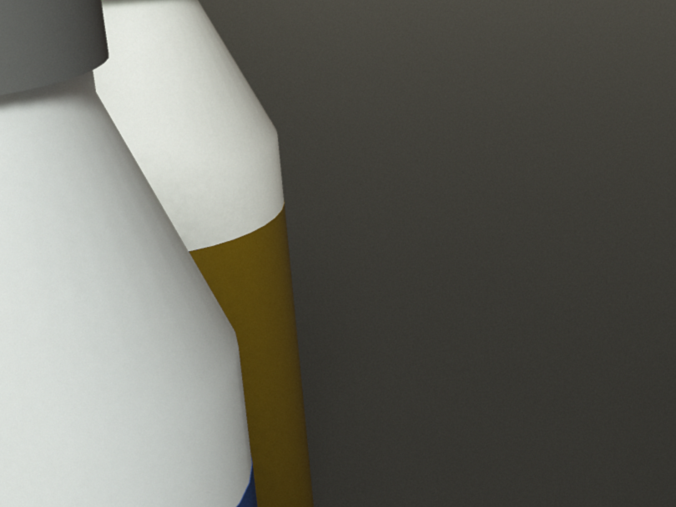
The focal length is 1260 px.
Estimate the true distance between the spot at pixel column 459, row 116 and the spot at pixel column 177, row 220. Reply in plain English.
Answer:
Approximately 44.6 centimeters.
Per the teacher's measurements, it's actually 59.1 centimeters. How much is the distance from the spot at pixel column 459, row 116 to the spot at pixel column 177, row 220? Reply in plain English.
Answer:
Straight line: 59.1 centimeters.
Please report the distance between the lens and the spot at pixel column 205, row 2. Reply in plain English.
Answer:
144.3 centimeters.
